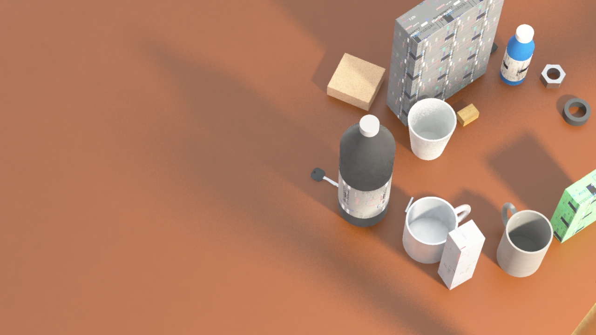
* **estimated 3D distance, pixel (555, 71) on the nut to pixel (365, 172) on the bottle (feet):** 1.7
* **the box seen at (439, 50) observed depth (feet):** 6.4
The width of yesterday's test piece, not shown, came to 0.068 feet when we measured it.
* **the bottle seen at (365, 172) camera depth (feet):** 6
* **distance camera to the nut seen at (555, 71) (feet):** 7.1
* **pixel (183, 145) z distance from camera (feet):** 7
